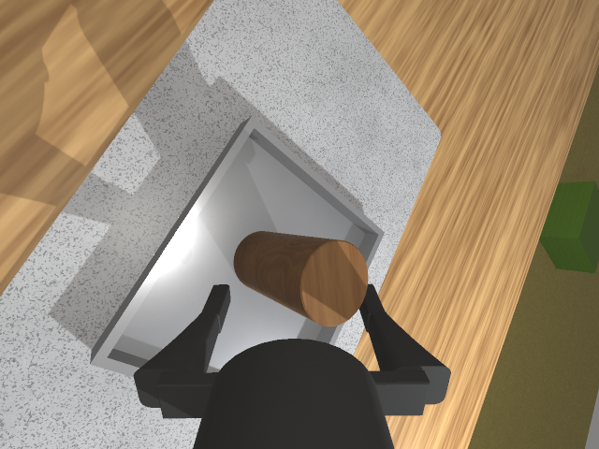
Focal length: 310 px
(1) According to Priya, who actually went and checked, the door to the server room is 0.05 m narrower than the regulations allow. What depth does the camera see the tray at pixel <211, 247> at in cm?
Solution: 18.9cm
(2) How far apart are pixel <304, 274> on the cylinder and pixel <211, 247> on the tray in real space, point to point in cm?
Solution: 8.3cm
